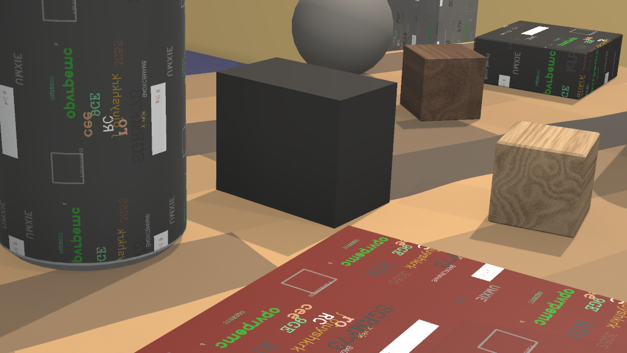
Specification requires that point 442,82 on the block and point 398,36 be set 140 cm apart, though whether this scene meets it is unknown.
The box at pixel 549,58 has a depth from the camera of 61.1 cm.
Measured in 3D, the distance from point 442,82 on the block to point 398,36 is 136.4 cm.
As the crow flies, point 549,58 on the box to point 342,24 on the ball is 13.2 cm.
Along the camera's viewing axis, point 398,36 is 188.8 cm out.
